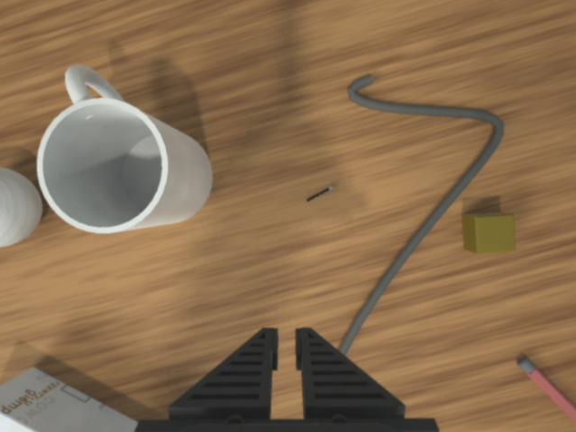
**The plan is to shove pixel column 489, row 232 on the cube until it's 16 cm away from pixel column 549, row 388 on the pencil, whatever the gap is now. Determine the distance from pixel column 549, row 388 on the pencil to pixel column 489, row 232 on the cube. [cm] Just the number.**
12.4

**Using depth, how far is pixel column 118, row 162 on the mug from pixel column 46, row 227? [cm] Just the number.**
8.1

